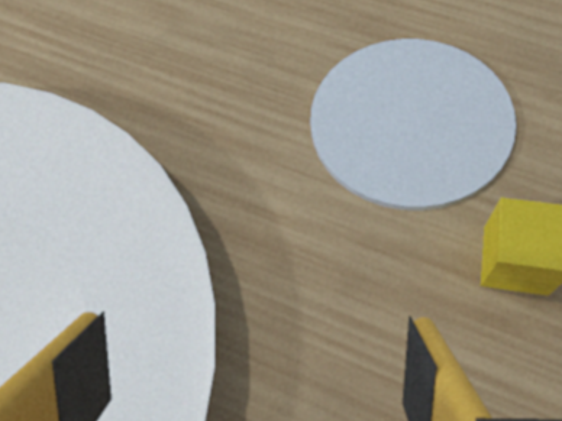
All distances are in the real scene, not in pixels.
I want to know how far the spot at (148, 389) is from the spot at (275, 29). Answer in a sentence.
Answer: The direct distance between the spot at (148, 389) and the spot at (275, 29) works out to 19.7 centimeters.
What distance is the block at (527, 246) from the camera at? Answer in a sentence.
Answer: The distance from the camera to the block at (527, 246) is 19.9 centimeters.
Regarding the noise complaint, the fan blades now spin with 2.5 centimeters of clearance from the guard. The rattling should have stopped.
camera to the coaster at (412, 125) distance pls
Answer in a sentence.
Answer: The coaster at (412, 125) is at a depth of 25.9 centimeters.
